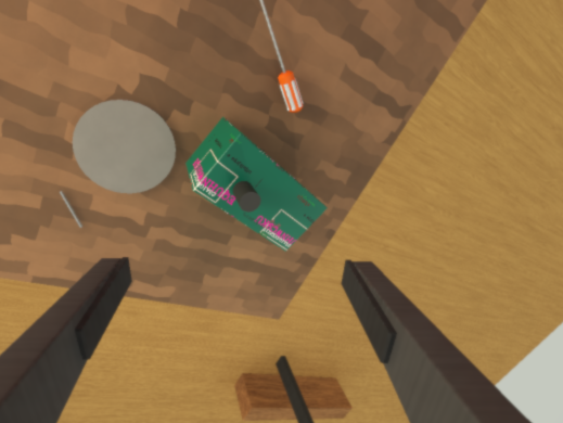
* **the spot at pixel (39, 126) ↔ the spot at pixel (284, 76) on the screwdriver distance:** 255mm.
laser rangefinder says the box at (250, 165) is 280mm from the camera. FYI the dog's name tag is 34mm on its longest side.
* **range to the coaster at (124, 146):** 294mm.
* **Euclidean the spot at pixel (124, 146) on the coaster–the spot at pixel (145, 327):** 1576mm.
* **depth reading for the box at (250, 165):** 280mm.
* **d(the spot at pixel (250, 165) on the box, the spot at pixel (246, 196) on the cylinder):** 36mm.
